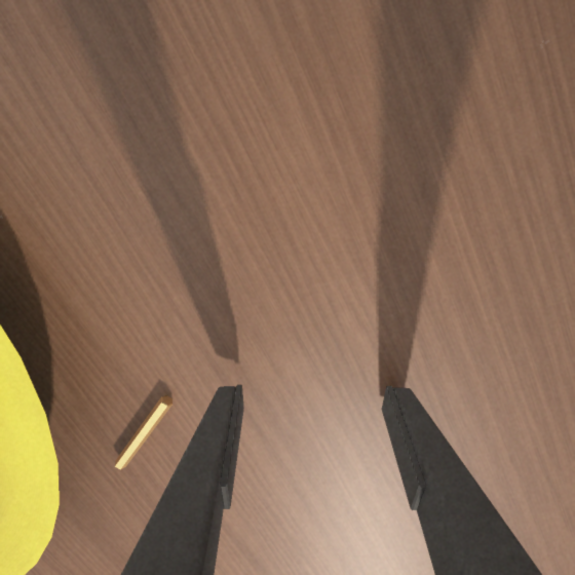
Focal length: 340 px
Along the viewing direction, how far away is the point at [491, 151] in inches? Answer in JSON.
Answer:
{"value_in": 3.7}
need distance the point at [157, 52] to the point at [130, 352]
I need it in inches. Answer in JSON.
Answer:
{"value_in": 3.9}
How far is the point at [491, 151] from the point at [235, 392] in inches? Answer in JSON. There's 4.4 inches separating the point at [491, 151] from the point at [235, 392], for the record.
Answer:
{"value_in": 4.4}
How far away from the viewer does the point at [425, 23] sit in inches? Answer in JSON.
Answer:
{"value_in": 3.6}
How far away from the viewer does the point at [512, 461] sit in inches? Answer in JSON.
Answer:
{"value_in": 5.4}
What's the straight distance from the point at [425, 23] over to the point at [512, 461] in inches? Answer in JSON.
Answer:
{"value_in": 6.1}
